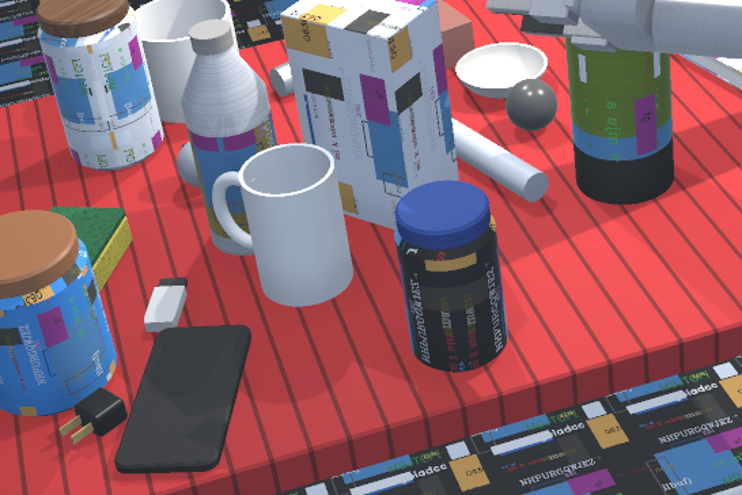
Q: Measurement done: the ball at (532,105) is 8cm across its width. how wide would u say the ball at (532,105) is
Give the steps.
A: True size = 8.0 cm (as stated)
So the width is 8.0 cm.
